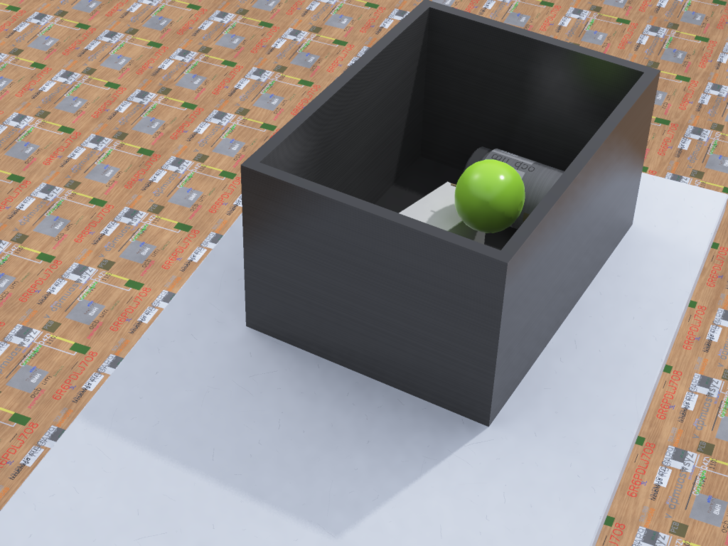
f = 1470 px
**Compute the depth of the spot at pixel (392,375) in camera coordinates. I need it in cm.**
156 centimetres

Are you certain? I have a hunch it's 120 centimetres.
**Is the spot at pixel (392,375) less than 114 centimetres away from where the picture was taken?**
no

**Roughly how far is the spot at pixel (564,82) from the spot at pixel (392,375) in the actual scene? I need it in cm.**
42 centimetres

